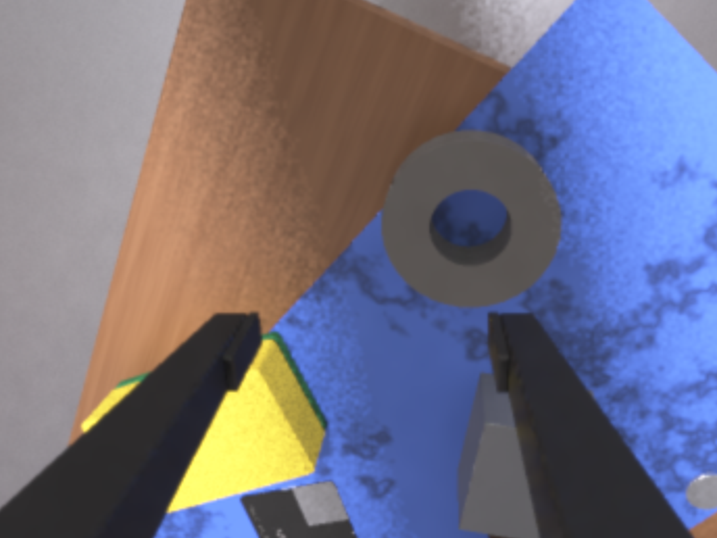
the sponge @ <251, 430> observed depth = 248 mm
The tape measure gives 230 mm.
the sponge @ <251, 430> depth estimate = 230 mm
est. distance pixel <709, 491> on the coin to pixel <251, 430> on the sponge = 207 mm
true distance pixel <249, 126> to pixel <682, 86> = 158 mm
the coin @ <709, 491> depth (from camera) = 245 mm
